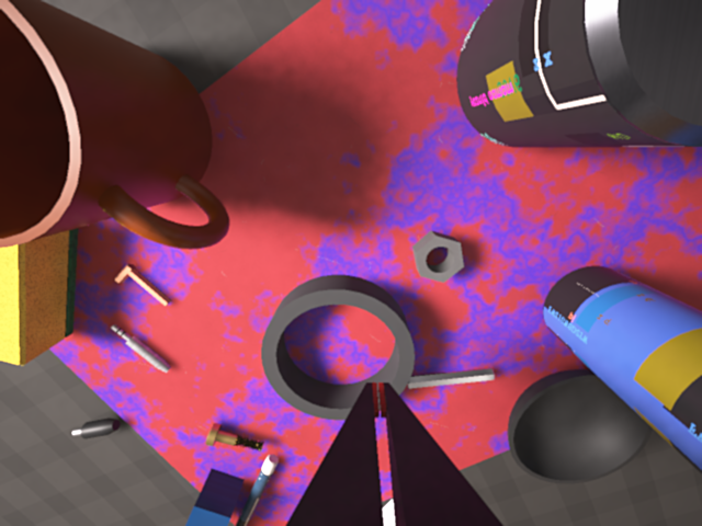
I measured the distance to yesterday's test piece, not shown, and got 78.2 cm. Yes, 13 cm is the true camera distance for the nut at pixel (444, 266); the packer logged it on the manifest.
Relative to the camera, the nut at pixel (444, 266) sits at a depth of 13 cm.
